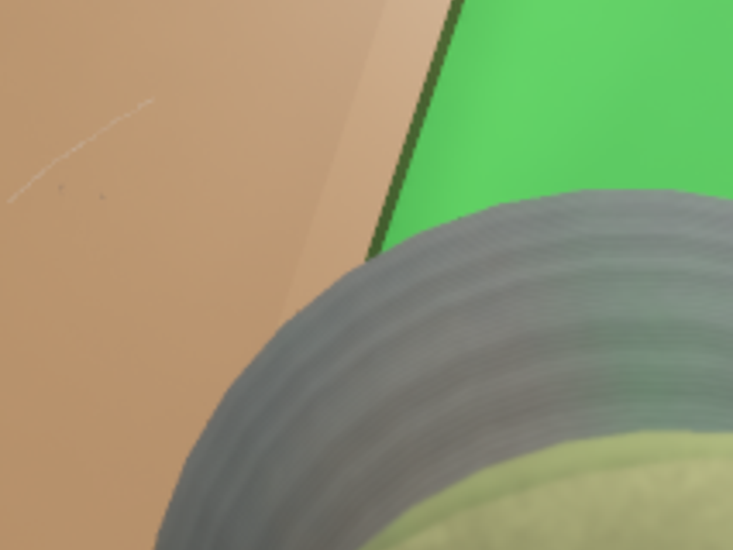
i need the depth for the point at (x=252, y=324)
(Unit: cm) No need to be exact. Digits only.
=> 17
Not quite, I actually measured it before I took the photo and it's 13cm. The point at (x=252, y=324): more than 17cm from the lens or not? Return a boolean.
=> False
